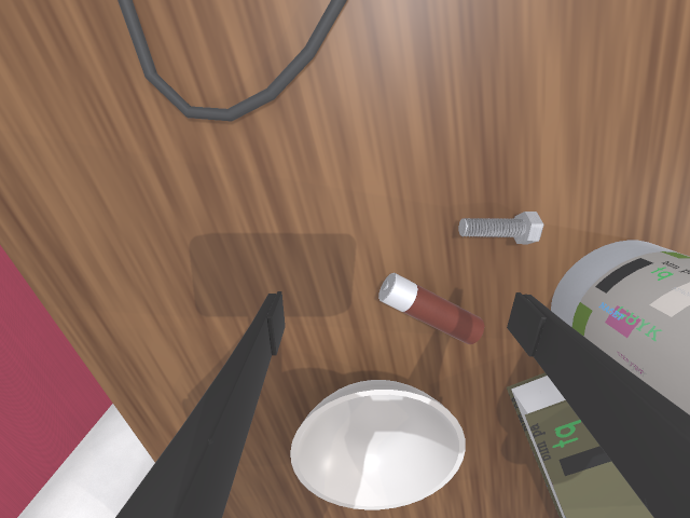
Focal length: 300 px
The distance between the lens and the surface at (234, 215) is 13.1 cm.
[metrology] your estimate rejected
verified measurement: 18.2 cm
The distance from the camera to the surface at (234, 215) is 18.2 cm.
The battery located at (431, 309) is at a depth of 18.7 cm.
